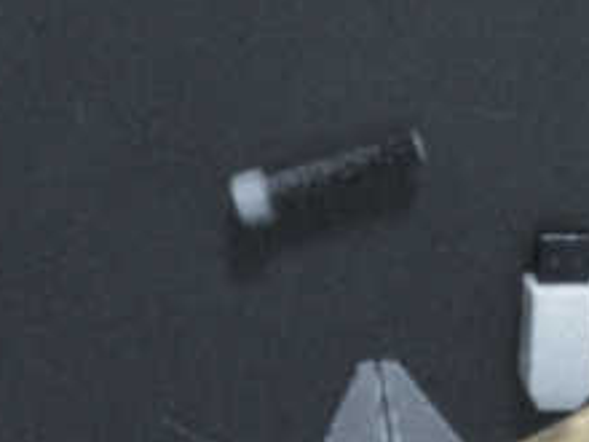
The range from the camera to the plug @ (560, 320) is 19 cm.
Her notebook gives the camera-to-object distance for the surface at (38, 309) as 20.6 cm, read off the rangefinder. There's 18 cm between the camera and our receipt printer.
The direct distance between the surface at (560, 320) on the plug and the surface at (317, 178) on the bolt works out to 6.4 cm.
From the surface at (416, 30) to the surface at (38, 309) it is 11.3 cm.
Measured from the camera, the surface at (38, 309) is 20.6 cm away.
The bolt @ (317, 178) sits 18.1 cm from the camera.
